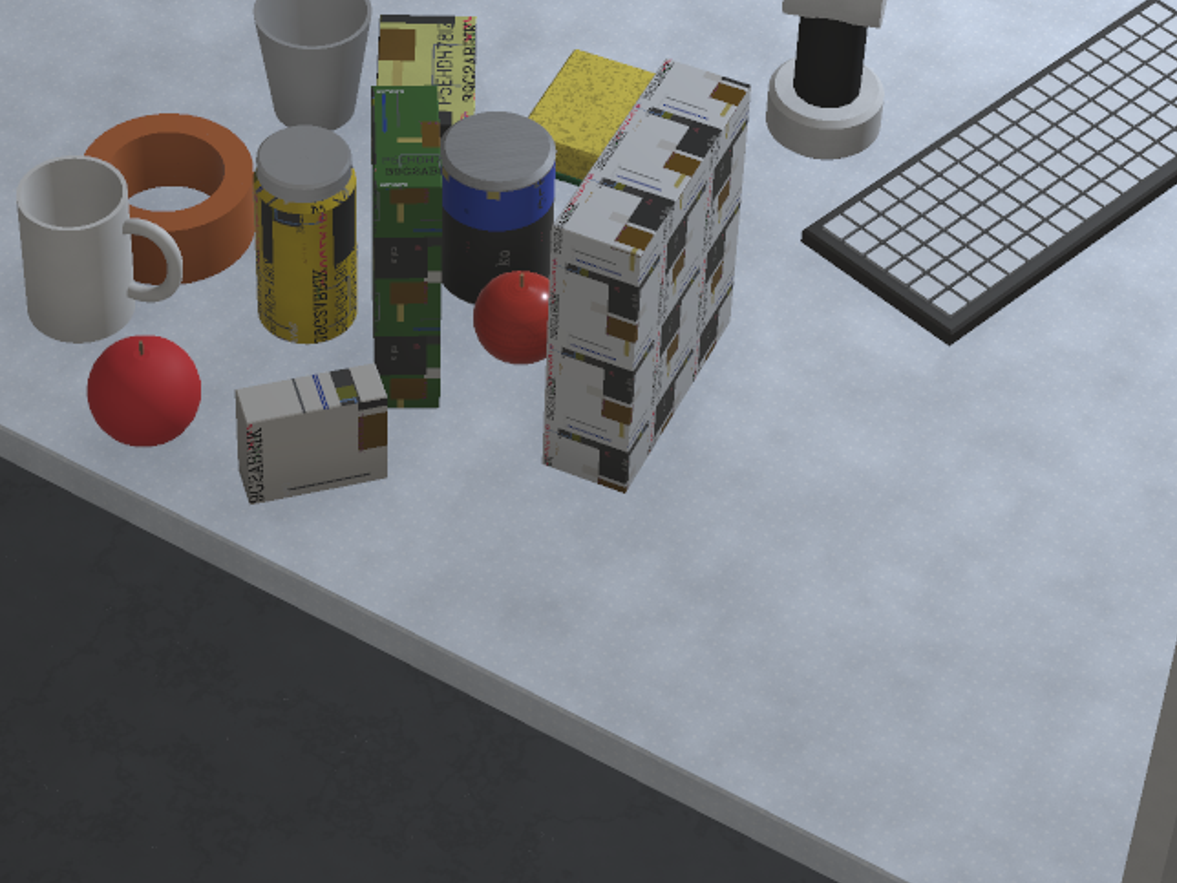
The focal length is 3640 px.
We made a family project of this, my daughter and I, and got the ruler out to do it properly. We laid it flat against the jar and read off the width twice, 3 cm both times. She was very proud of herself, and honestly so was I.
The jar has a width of 3 cm.
